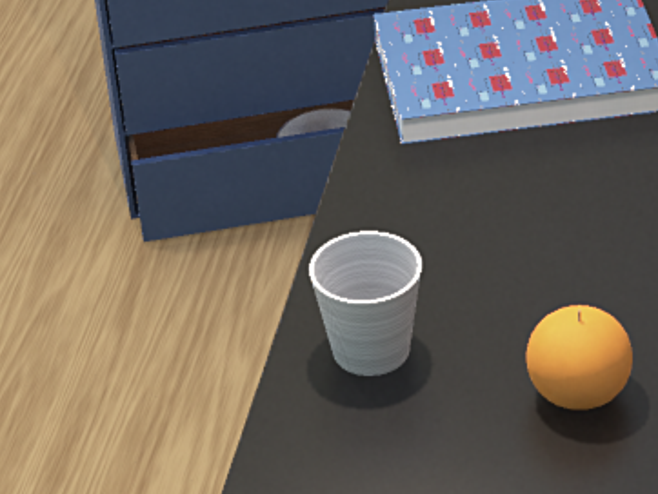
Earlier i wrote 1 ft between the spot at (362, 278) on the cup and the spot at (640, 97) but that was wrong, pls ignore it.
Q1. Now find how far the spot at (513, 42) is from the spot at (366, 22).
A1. About 3.8 ft, straight-line.

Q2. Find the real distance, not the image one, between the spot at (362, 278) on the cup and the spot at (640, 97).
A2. The distance is about 1.2 ft.

